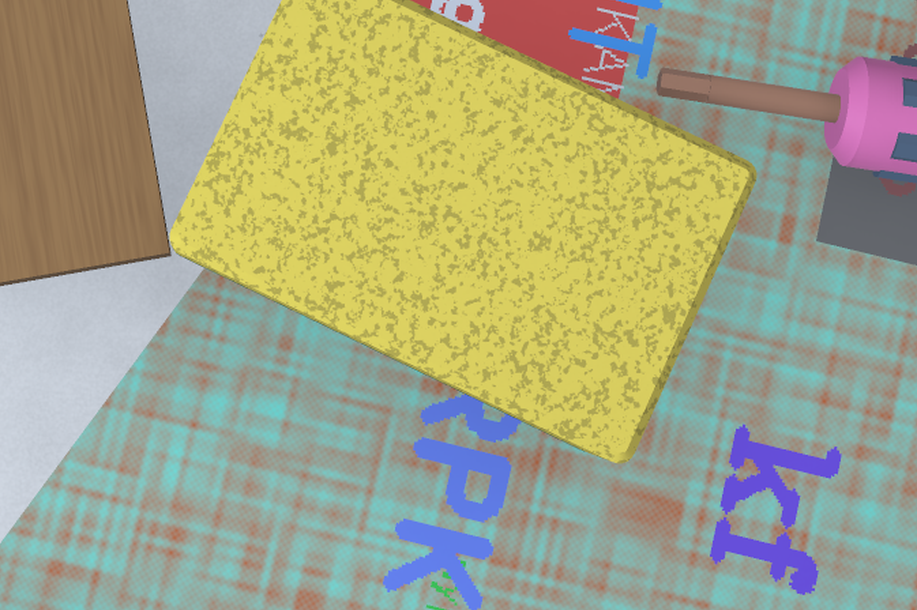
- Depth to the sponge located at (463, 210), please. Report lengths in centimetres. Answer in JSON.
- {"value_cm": 42.7}
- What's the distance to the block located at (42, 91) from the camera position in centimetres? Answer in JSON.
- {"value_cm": 43.7}
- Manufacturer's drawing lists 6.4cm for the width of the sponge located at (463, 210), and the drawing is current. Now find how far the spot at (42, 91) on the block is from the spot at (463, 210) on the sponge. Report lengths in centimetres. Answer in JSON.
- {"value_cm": 8.6}
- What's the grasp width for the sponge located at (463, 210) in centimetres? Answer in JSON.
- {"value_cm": 6.4}
